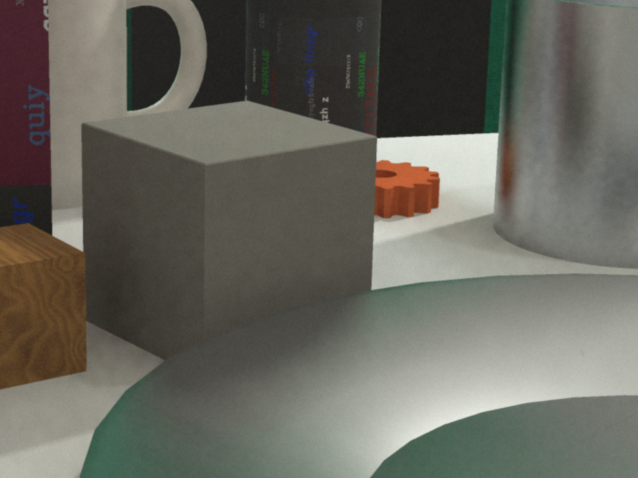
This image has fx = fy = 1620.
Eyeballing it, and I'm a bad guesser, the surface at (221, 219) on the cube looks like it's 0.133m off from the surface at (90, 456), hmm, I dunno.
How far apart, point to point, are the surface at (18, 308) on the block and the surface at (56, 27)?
0.177m

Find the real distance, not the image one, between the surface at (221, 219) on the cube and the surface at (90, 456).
0.1m

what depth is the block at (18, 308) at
0.409m

